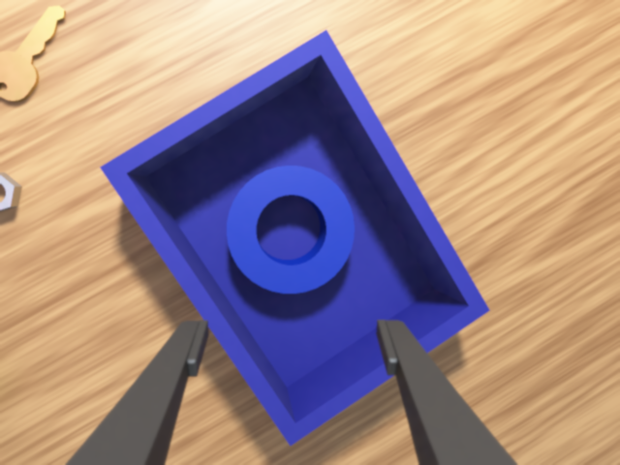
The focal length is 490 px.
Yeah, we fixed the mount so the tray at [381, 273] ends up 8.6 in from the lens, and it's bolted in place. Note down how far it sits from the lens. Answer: 8.6 in, going by the figure you gave.
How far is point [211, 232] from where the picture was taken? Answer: It's 8.1 in away.
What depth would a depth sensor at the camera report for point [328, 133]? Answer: 8.3 in from the camera.
